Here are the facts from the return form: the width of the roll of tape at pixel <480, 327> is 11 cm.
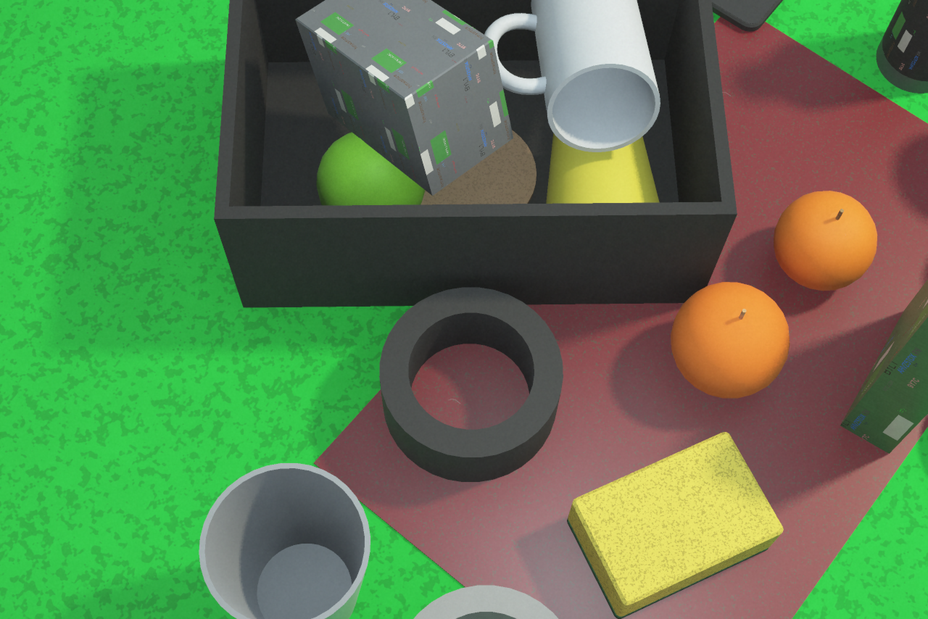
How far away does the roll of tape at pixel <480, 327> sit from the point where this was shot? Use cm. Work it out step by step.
True size ≈ 11.0 cm (as stated)
Edge pixels: (380, 384), (561, 384)
Apparent size = 561 - 380 = 181 px
Focal length ≈ 1310 px
Depth = focal length × true size / apparent size = 1310 × 11.0 / 181 = 79.6 cm
